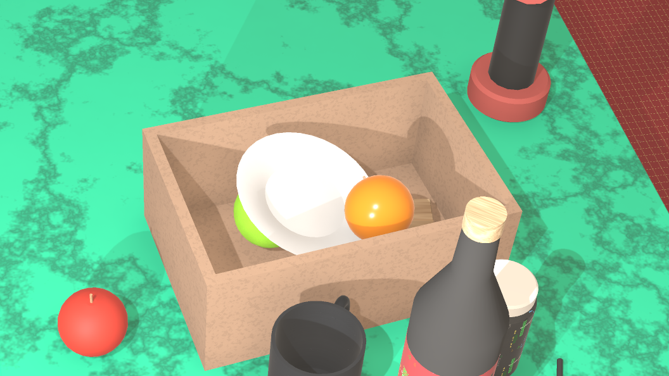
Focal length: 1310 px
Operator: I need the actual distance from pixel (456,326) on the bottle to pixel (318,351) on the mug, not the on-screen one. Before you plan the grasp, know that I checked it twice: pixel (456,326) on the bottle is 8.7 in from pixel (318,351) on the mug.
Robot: The segment joining pixel (456,326) on the bottle and pixel (318,351) on the mug has a length of 8.7 in.
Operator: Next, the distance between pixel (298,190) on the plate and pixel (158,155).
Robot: Pixel (298,190) on the plate and pixel (158,155) are 5.3 in apart.
